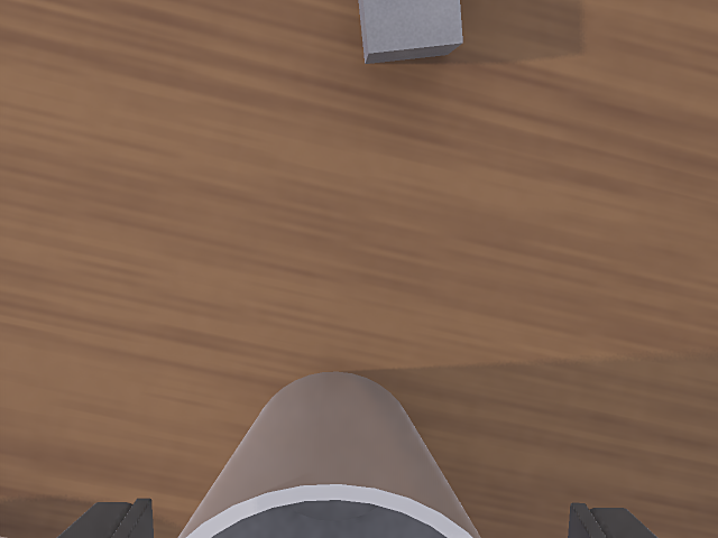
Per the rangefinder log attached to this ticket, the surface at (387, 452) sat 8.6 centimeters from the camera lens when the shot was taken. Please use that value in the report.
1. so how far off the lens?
8.6 centimeters
